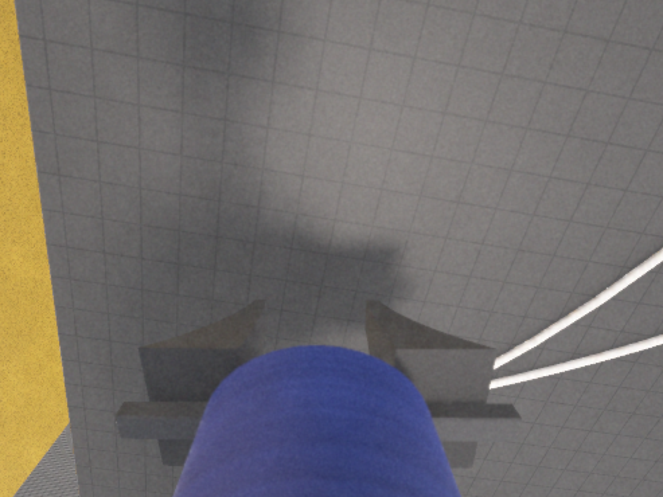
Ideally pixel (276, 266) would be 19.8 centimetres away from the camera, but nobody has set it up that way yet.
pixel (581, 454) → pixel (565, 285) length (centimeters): 12.6
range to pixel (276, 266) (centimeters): 16.1
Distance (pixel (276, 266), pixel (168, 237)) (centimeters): 5.2
